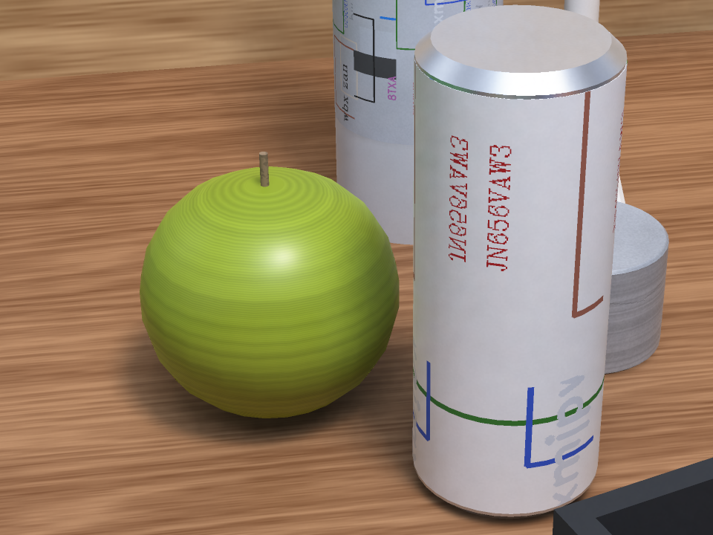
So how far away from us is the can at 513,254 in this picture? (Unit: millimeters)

409

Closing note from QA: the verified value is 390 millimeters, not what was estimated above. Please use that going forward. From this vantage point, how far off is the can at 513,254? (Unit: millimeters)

390

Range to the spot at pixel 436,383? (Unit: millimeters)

420

